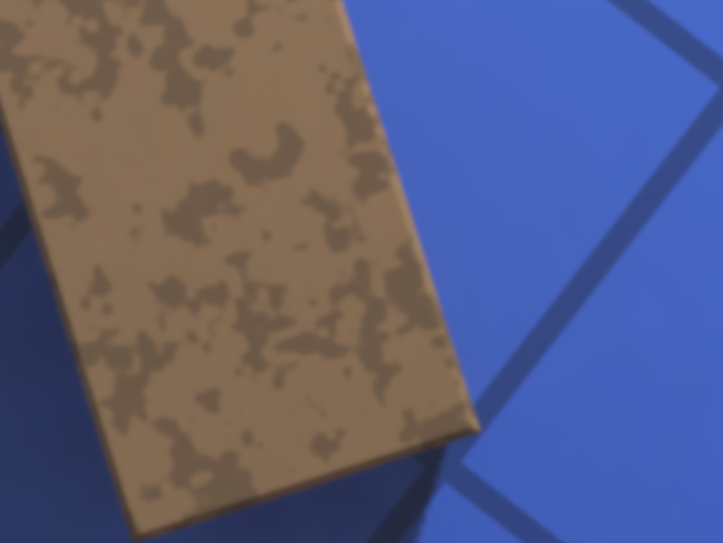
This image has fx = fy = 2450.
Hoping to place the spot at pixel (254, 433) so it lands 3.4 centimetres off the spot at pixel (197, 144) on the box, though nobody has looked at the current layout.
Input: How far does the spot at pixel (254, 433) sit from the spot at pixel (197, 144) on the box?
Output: 2.8 centimetres
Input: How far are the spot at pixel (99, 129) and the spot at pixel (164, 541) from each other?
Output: 7.1 centimetres
